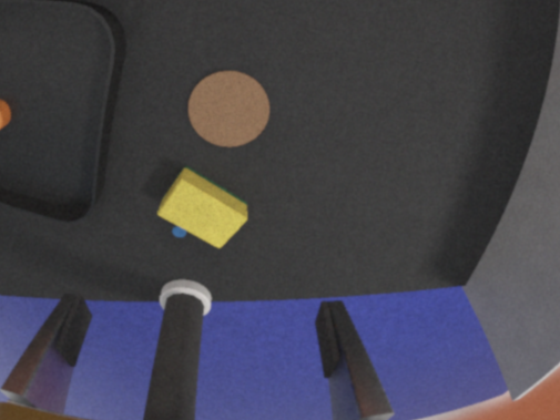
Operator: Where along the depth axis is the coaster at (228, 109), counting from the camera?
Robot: 0.342 m.
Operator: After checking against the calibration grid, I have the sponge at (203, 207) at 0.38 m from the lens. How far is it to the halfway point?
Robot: 0.19 m.
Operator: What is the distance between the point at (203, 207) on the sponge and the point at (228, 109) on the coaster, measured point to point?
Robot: 0.123 m.
